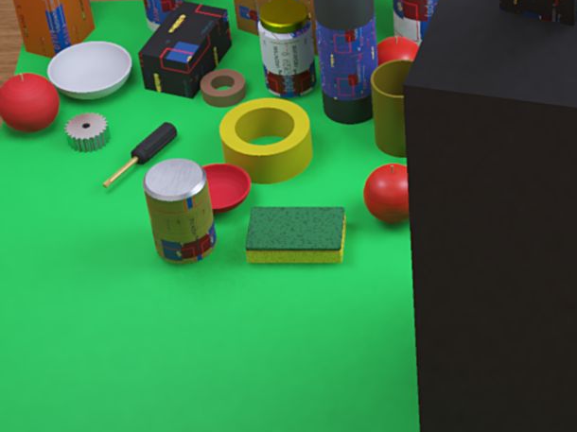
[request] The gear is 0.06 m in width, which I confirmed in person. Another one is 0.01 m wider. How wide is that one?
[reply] That comes to 0.07 m.
